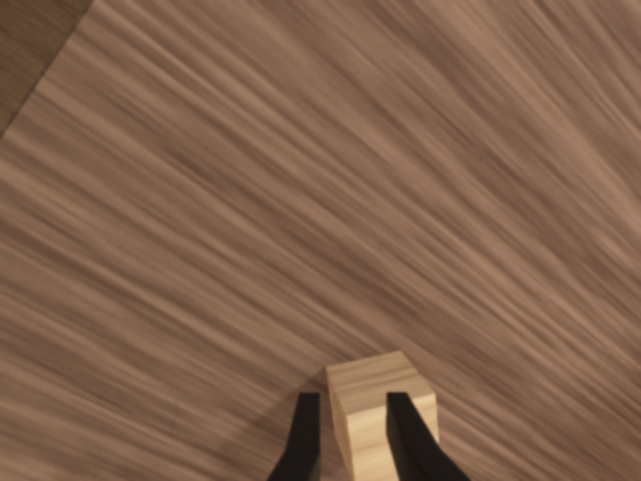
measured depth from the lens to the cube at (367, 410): 0.141 m.
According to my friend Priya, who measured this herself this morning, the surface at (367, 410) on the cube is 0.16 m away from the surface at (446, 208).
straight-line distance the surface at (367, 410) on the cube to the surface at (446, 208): 0.16 m.
